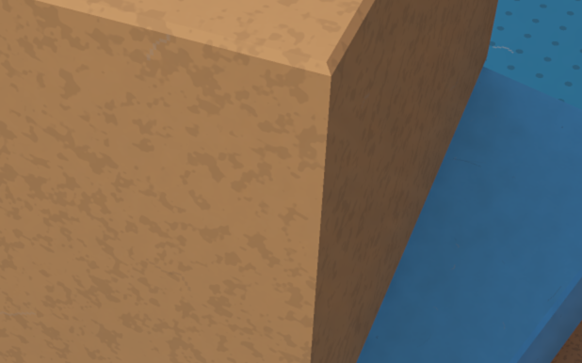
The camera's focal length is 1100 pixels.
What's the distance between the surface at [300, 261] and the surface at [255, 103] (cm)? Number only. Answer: 2.1
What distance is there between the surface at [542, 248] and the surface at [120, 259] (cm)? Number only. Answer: 8.5
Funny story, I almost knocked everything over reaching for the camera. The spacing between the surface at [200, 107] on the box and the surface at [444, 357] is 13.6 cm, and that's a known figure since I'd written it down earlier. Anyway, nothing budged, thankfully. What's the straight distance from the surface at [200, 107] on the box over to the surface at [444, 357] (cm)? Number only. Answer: 13.6
